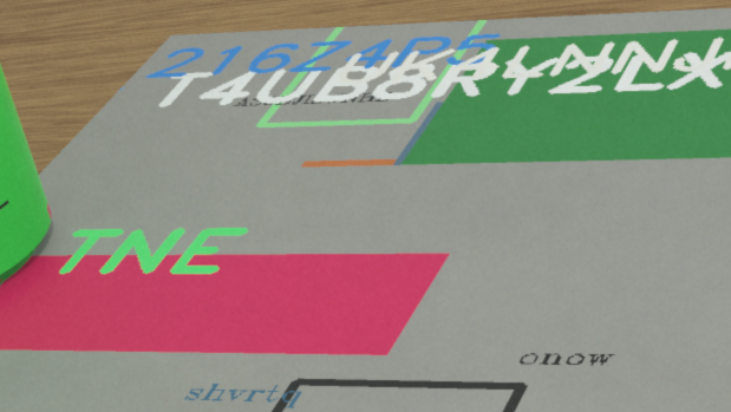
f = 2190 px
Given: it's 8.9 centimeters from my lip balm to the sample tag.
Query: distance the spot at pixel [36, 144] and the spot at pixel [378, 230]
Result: 17.4 centimeters
